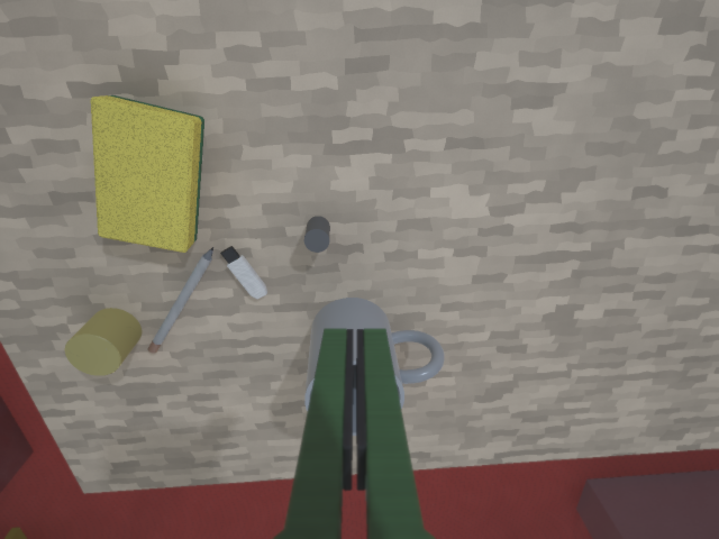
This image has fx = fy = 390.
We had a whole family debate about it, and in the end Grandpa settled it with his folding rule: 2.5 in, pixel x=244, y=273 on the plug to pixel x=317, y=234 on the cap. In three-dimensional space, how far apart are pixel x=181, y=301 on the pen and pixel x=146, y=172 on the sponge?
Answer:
3.6 in
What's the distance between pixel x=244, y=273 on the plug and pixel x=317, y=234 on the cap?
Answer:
2.5 in
